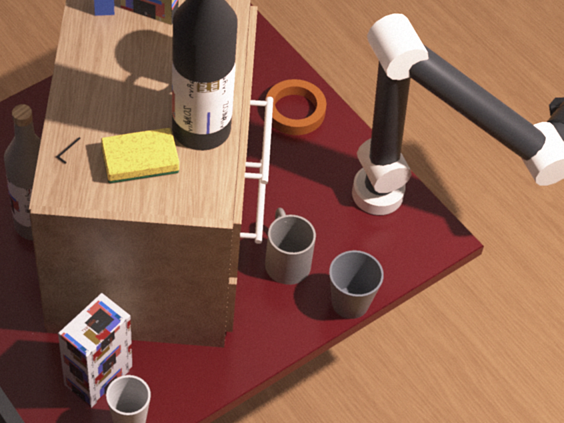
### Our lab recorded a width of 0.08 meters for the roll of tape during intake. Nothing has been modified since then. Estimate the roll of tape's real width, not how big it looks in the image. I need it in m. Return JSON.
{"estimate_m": 0.08}

